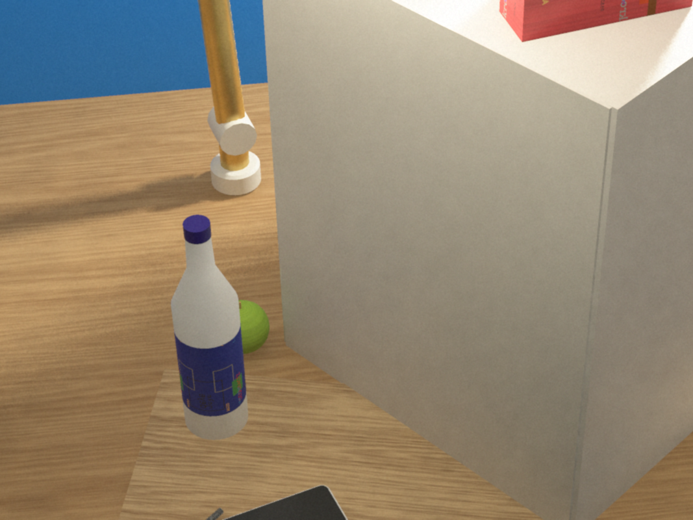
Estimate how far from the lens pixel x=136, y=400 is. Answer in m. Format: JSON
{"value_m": 2}

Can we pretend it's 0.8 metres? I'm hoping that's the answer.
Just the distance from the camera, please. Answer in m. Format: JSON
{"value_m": 2}

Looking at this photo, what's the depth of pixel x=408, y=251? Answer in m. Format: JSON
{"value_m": 1.8}

